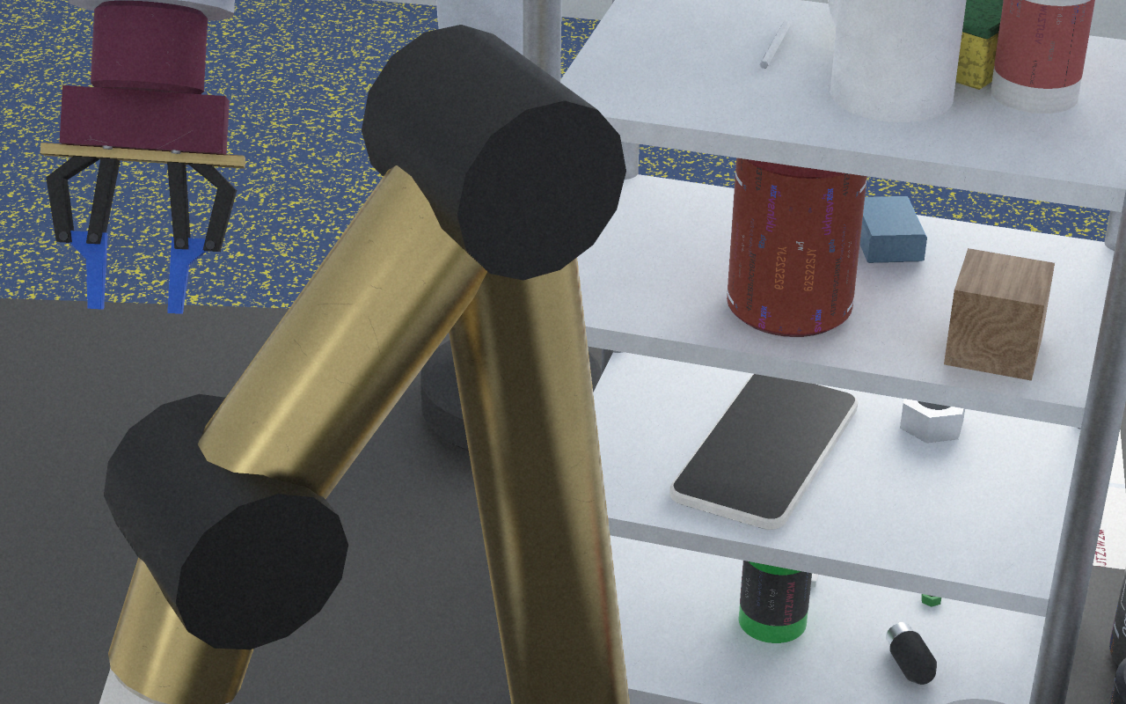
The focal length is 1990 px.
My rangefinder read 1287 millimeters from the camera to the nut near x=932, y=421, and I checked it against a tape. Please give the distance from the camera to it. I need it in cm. 128.7 centimeters
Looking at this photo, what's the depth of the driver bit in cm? 115.2 centimeters
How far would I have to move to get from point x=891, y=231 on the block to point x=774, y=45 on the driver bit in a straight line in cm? 14.5 centimeters
